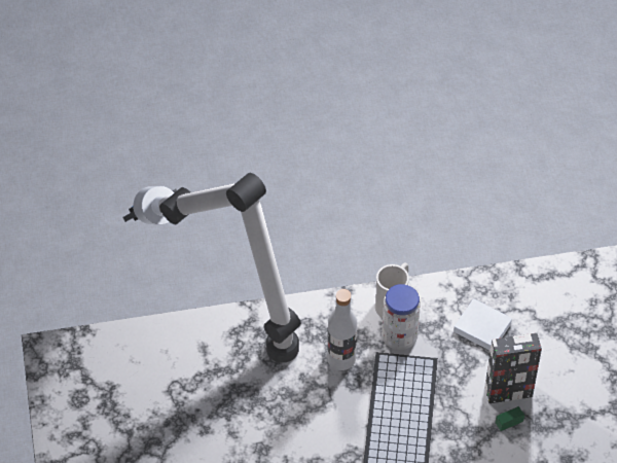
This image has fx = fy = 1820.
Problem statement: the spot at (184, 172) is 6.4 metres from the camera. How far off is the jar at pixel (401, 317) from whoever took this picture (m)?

4.67 metres

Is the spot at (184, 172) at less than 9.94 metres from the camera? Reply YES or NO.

YES

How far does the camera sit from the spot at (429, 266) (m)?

6.16 metres

